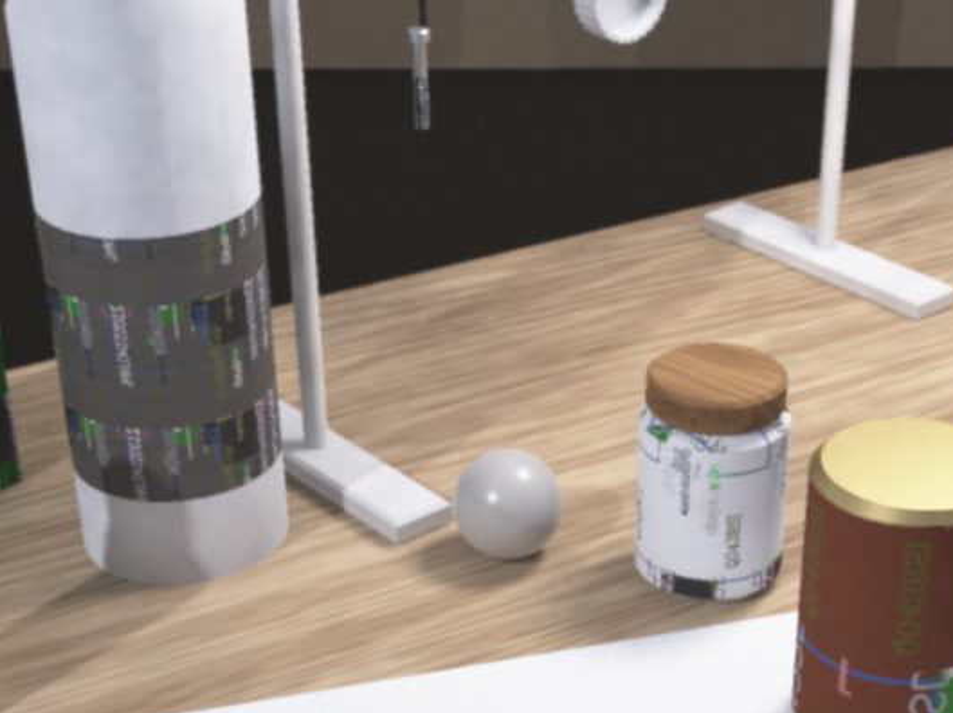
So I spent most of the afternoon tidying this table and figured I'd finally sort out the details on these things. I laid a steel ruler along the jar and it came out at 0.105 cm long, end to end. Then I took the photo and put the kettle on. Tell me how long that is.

It looks closer to 0.105 meters, so I'd double-check that 0.105 cm.

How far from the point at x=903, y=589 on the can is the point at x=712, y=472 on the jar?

~0.124 meters

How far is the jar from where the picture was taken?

Maybe 0.796 meters.

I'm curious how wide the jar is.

The jar: about 0.059 meters.

